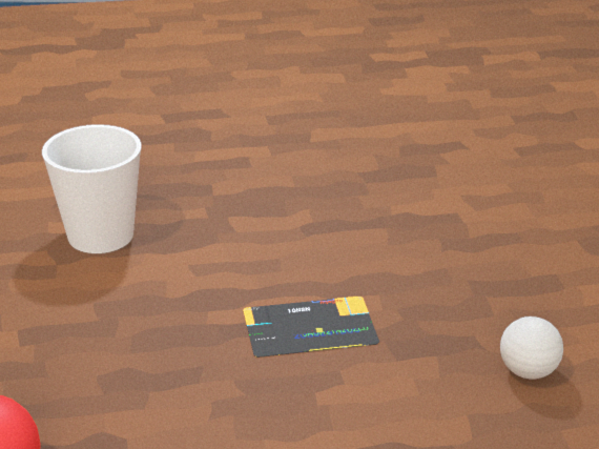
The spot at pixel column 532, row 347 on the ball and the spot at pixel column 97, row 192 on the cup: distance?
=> 324mm.
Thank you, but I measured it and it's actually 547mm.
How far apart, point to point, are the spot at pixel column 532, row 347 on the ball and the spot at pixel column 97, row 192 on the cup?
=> 547mm.
